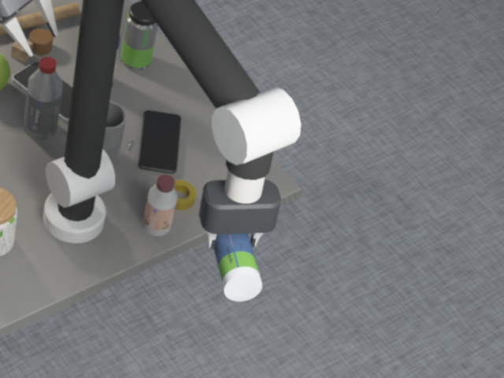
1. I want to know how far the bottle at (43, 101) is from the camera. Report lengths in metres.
2.56 m.
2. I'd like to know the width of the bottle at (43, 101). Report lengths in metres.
0.06 m.
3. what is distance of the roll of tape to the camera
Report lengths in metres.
2.59 m.
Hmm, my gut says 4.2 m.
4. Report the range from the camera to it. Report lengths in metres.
2.59 m.
